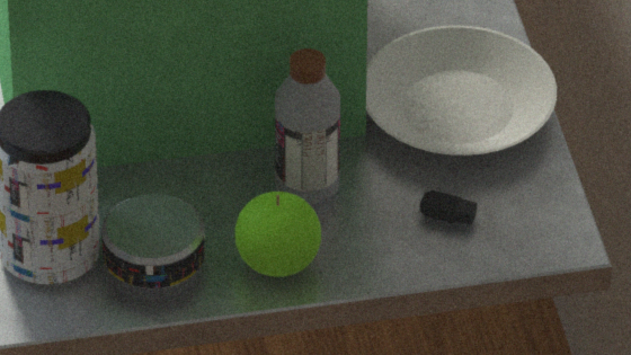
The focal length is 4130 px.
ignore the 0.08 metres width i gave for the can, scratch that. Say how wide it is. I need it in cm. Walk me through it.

Depth ≈ 338.6 cm
Edges: (101, 241), (204, 241)
Apparent size = 204 - 101 = 103 px
Actual size = depth * apparent size / focal length = 338.6 * 103 / 4130 = 8.4 cm
